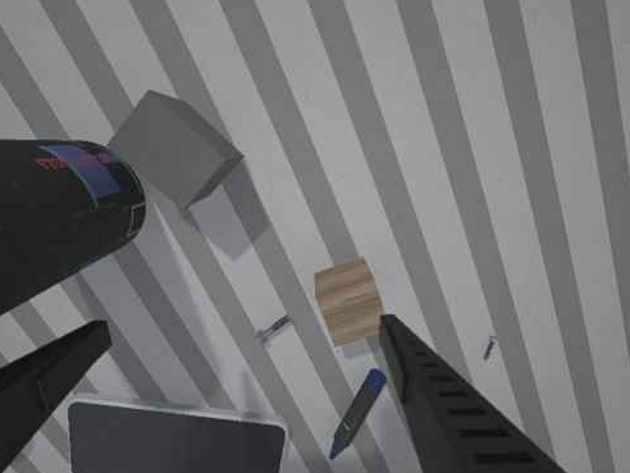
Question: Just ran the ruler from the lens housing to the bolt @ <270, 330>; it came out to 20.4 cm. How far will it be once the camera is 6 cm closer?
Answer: 14.4 cm

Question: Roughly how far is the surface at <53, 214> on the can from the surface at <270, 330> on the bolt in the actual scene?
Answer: 13.1 cm

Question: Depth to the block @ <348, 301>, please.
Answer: 17 cm

